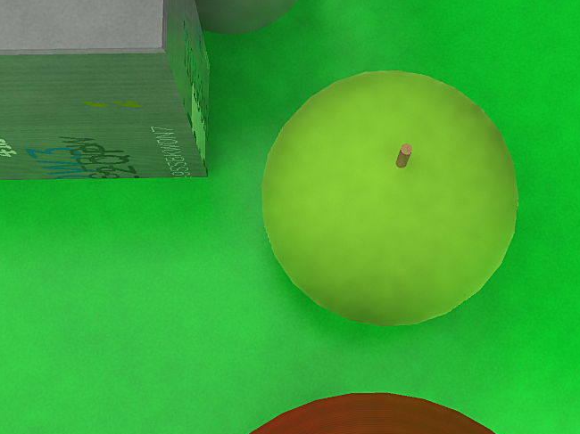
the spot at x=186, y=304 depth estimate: 26 cm
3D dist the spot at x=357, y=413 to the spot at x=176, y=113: 10 cm
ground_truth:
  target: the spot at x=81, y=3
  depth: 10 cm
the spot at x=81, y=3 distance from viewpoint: 10 cm
